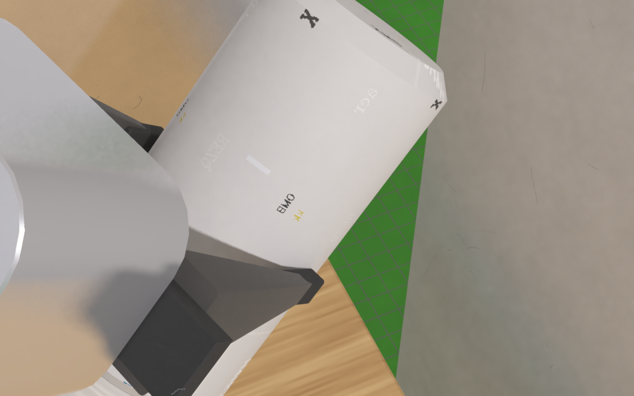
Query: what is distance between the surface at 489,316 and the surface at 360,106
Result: roughly 44 cm
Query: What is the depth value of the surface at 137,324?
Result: roughly 20.9 cm
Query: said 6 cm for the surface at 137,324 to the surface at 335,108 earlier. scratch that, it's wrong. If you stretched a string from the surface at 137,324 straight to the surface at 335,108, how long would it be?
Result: roughly 8.8 cm
